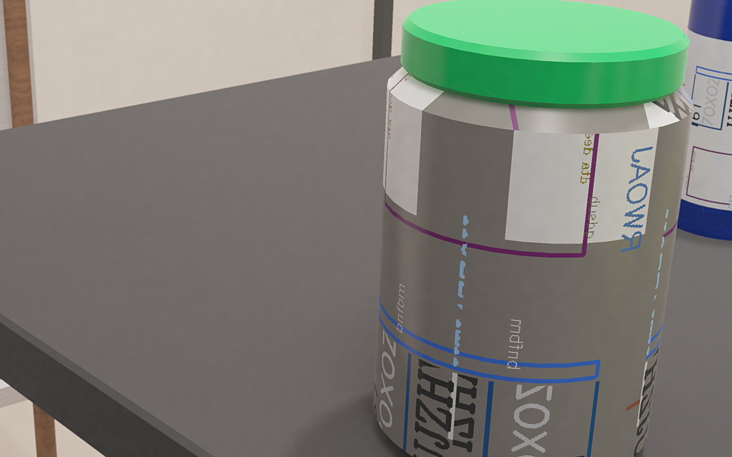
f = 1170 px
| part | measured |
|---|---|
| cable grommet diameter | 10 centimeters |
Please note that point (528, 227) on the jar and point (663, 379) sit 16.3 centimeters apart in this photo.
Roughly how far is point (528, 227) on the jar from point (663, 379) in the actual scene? 16.3 centimeters
